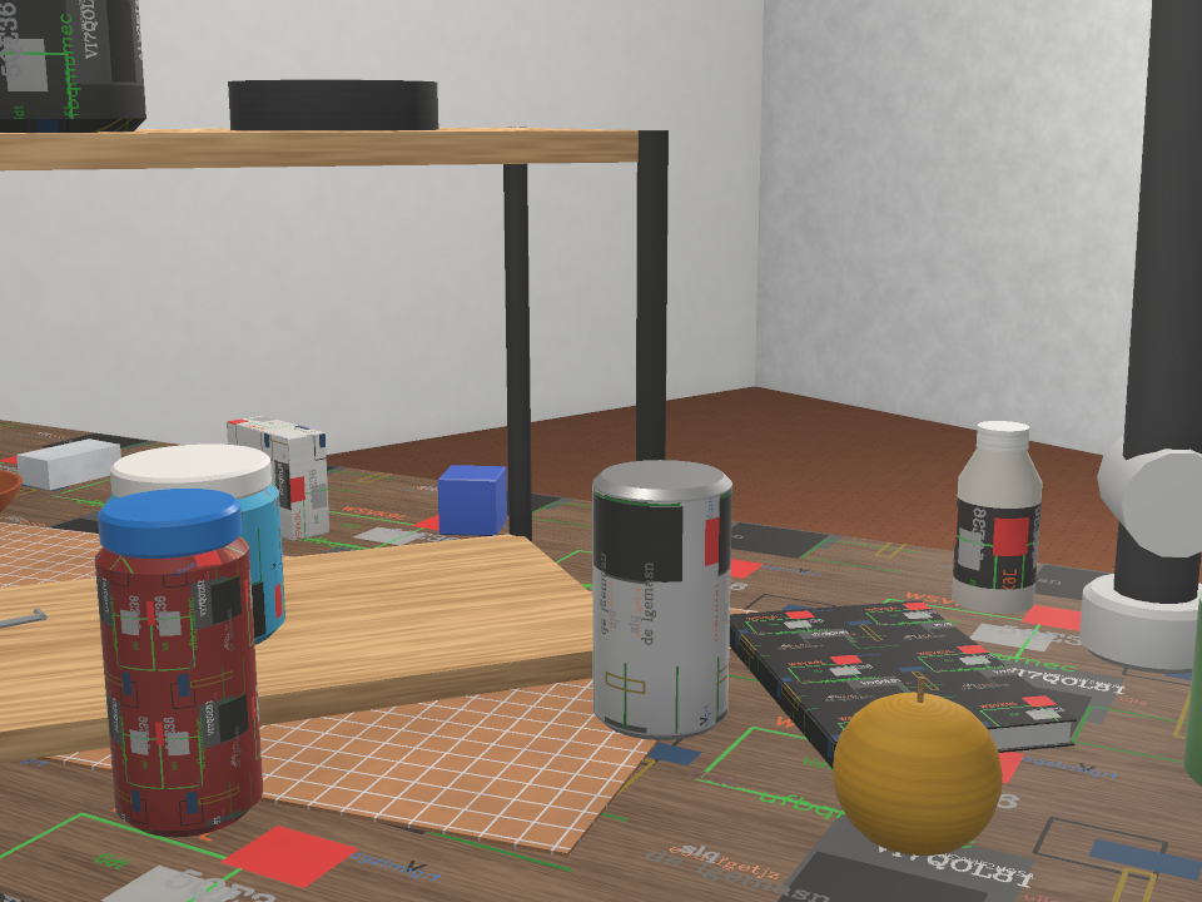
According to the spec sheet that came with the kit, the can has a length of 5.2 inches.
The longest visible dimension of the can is 5.2 inches.
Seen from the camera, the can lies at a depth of 26.3 inches.
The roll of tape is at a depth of 27.6 inches.
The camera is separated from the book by 29.6 inches.
